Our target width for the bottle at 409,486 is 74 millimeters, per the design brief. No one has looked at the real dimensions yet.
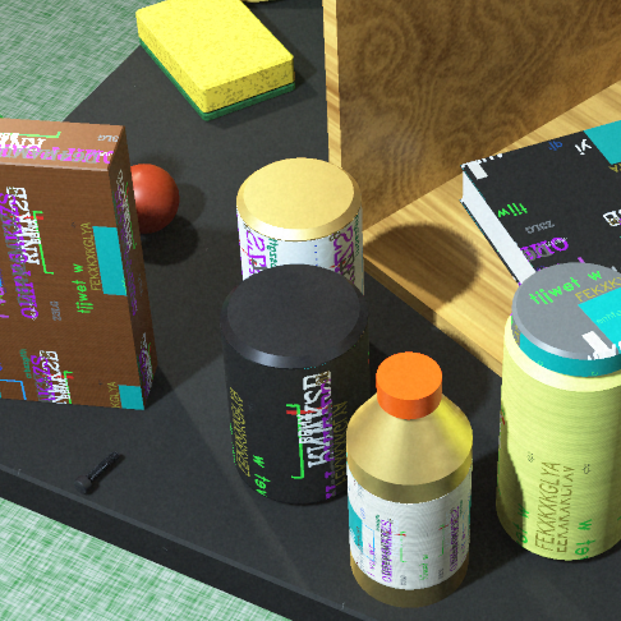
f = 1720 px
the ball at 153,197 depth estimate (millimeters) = 1038
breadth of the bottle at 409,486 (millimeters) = 58
